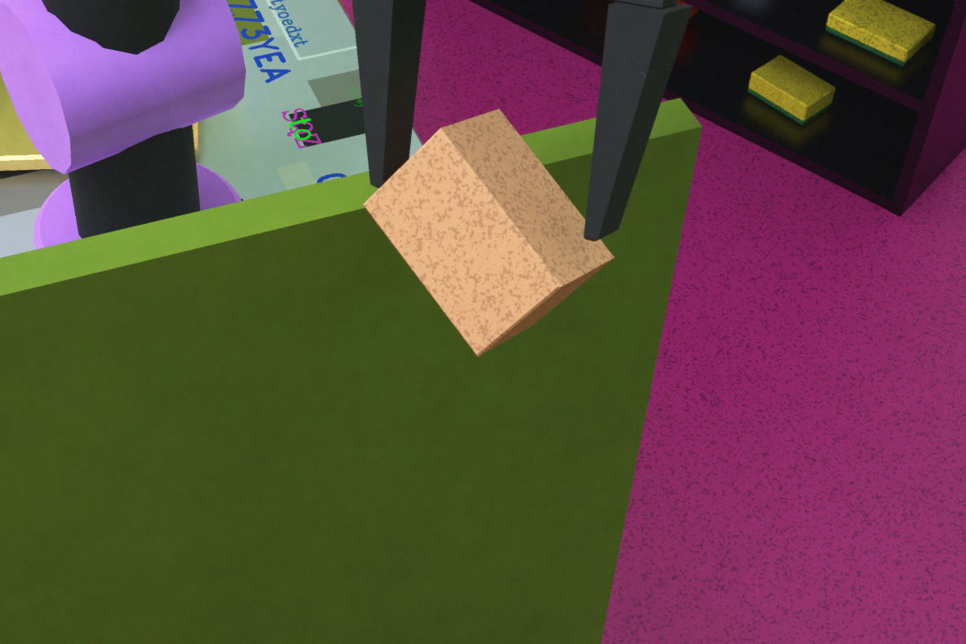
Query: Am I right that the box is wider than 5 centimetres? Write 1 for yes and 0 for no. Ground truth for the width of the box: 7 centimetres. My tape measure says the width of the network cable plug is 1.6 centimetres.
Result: 1
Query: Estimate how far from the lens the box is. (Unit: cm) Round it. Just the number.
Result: 65
